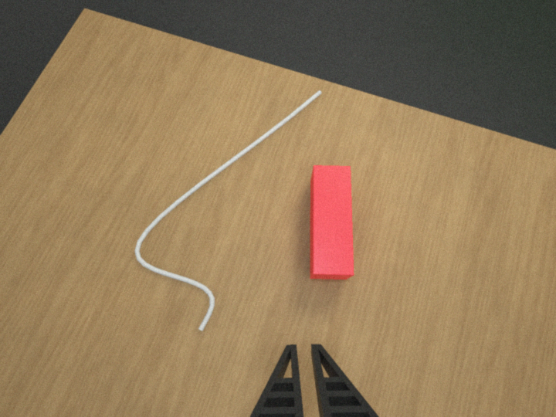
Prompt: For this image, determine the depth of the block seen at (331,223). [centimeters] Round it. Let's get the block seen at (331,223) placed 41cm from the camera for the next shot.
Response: 32cm

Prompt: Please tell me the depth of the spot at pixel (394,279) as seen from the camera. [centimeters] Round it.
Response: 34cm

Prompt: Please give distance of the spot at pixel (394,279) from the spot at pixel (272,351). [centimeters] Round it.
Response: 14cm

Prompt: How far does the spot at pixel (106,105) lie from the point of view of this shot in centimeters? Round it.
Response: 40cm

